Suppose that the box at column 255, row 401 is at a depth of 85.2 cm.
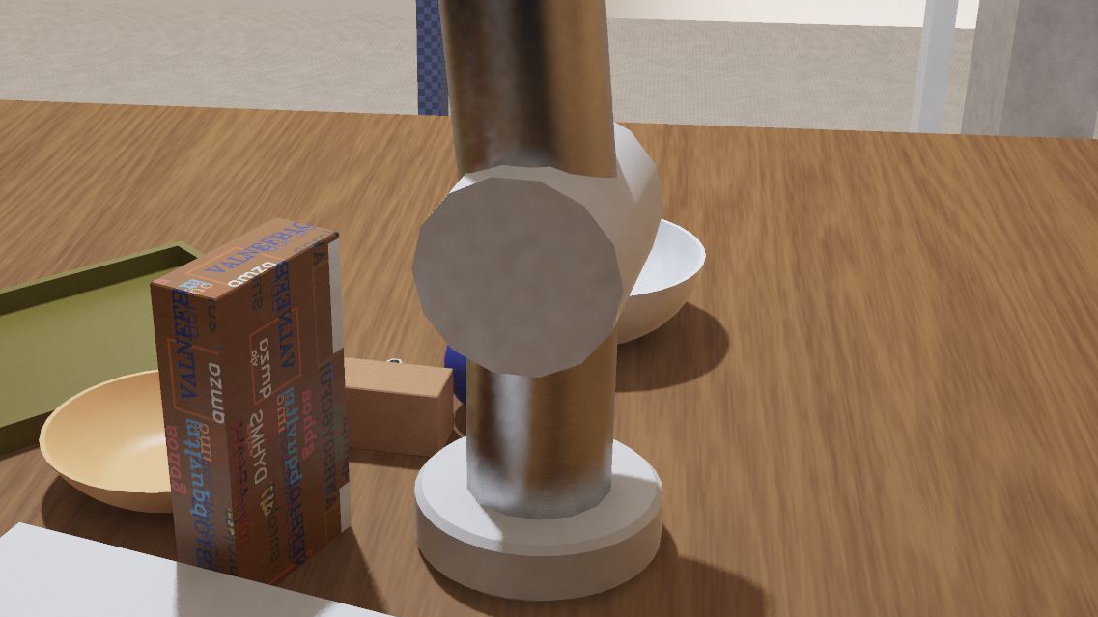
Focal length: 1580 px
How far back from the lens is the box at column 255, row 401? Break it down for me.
Depth: about 85.2 cm, as given
So the depth is 85.2 cm.
